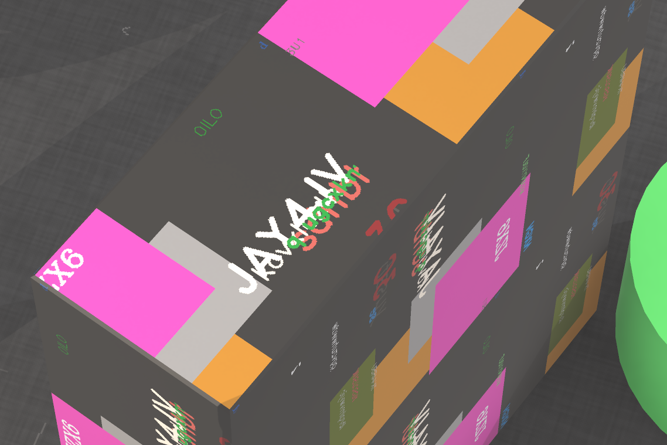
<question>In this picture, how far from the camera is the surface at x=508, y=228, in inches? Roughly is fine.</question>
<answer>29 inches</answer>
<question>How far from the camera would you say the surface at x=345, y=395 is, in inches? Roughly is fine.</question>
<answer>27 inches</answer>
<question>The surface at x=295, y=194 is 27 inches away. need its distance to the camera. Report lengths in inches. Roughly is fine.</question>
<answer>27 inches</answer>
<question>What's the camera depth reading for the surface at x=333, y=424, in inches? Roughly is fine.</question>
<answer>29 inches</answer>
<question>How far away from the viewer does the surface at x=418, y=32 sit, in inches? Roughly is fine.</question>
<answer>28 inches</answer>
